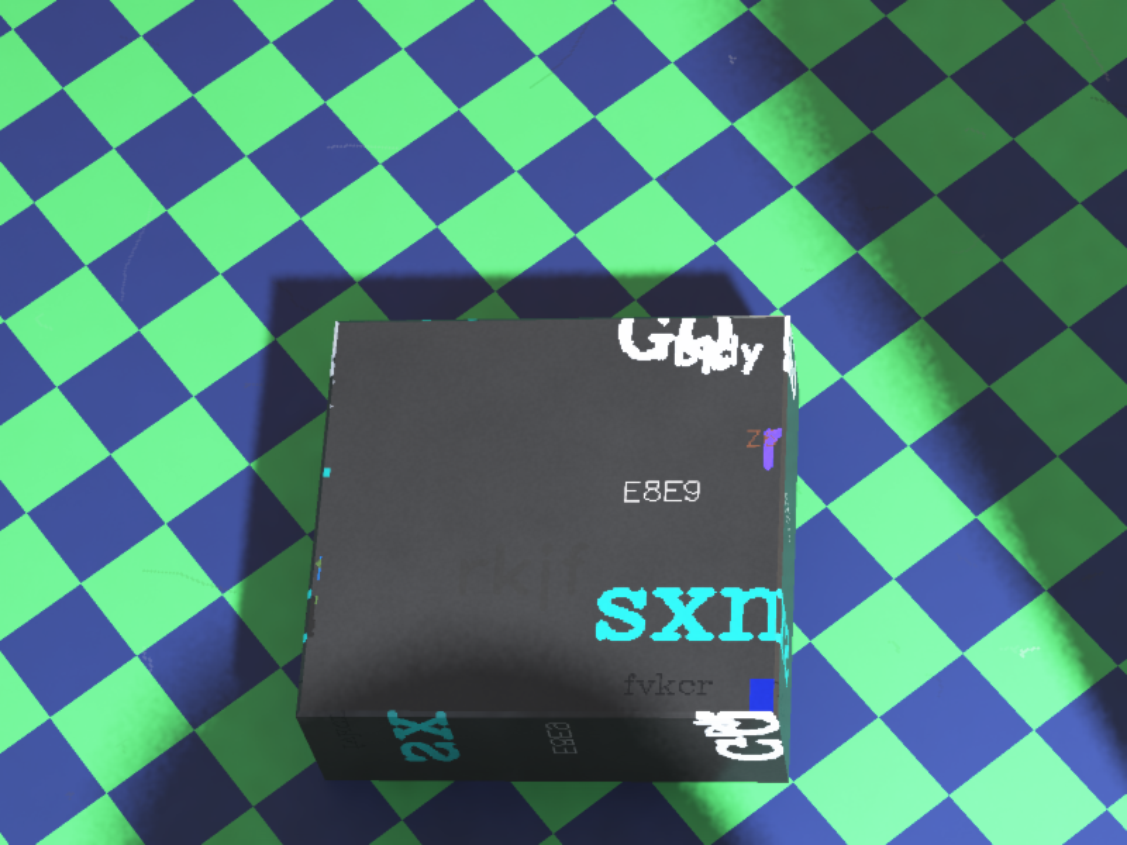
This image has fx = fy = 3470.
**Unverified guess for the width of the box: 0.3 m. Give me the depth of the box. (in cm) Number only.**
59.6

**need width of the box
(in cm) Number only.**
8.3

